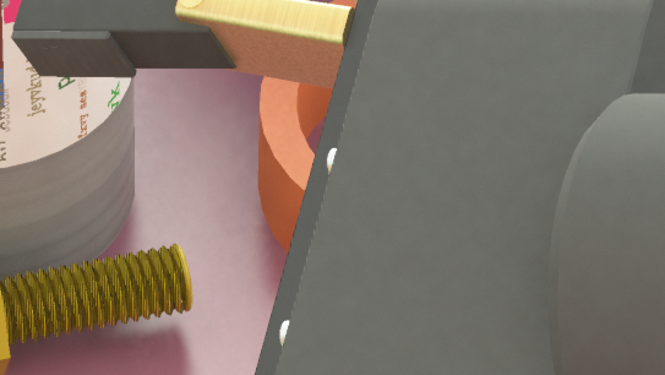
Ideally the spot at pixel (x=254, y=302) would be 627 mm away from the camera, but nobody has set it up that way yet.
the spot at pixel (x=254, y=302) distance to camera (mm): 1116
